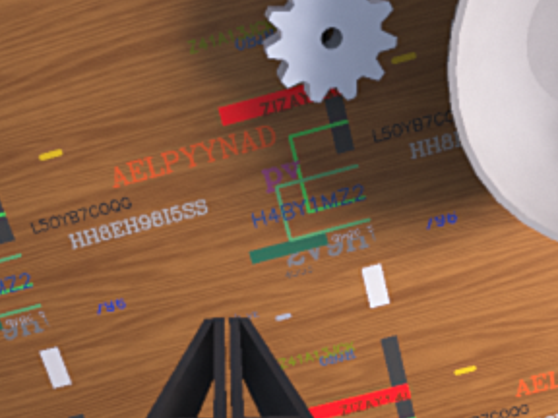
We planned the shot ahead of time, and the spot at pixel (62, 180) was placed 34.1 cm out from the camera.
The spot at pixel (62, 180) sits 34.1 cm from the camera.
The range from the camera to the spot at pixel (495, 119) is 33.3 cm.
